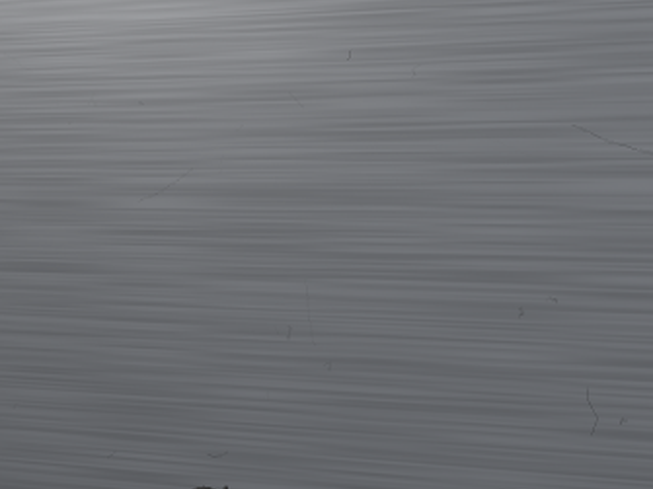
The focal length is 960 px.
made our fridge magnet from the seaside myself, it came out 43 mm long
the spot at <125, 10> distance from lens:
319 mm.
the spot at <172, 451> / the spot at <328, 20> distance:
144 mm.
